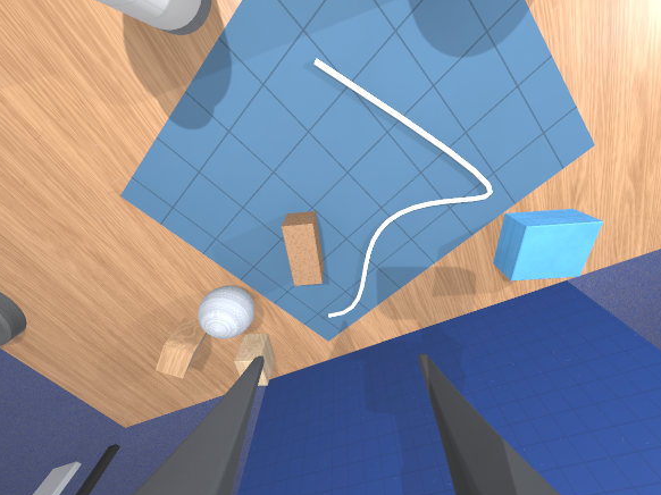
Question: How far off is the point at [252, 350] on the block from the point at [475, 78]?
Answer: 35.4 cm.

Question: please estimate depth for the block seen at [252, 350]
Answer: 32.1 cm.

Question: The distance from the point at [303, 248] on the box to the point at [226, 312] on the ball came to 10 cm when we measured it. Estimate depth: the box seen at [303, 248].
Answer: 23.7 cm.

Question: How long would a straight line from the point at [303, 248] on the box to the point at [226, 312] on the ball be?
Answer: 10 cm.

